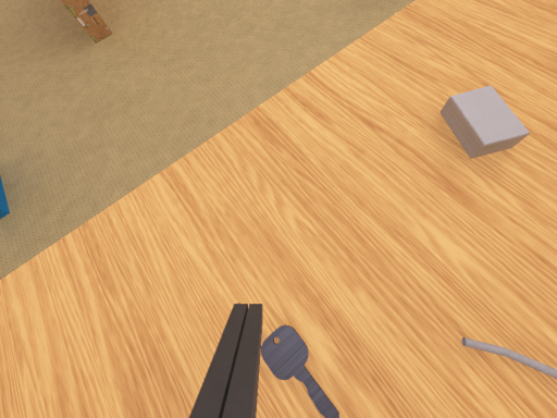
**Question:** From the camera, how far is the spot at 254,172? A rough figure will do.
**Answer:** 0.21m

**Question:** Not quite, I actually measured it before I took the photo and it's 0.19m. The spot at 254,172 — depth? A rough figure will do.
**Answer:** 0.19m

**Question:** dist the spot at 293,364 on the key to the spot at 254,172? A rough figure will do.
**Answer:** 0.13m

